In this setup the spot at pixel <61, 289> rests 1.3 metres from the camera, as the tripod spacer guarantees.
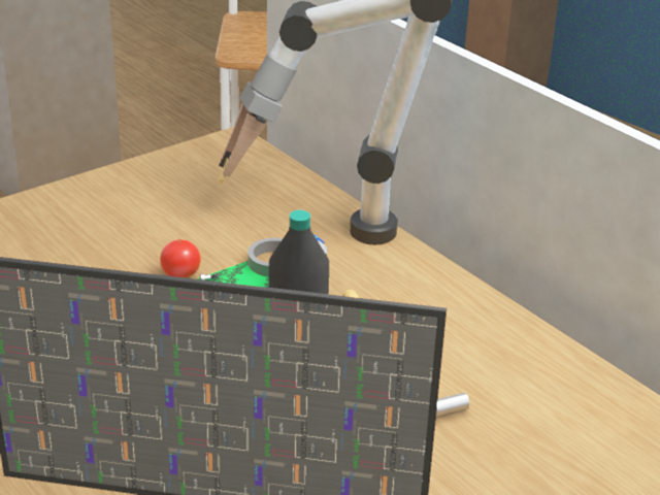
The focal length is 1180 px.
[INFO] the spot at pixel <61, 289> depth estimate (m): 1.3
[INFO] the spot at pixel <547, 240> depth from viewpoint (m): 2.03
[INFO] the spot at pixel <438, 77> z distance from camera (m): 2.12
